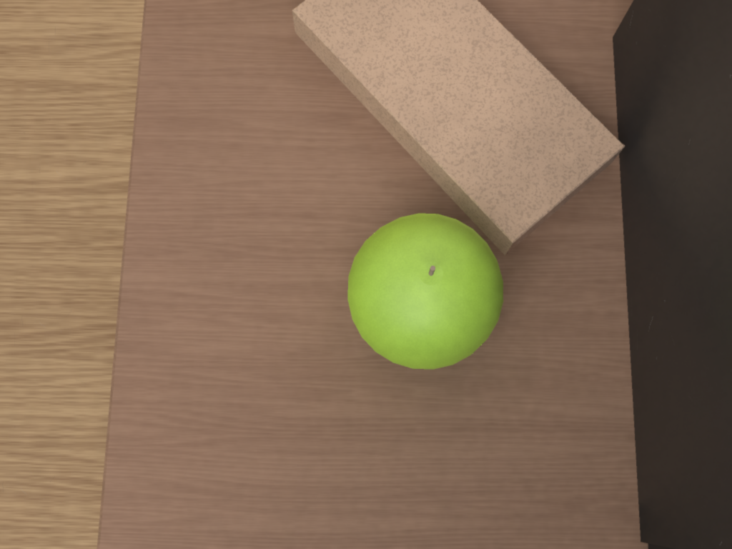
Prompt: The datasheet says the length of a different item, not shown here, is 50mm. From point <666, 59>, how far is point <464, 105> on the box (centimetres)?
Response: around 11.4 centimeters

